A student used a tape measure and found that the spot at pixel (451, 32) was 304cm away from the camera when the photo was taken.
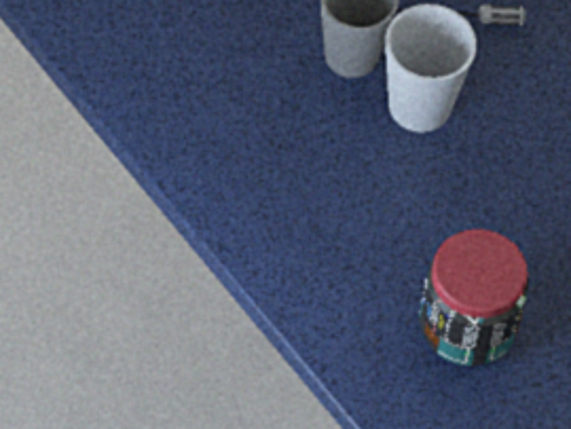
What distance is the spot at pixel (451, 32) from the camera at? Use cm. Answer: The stated value is 304cm.
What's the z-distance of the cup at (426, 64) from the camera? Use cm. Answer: 309cm.
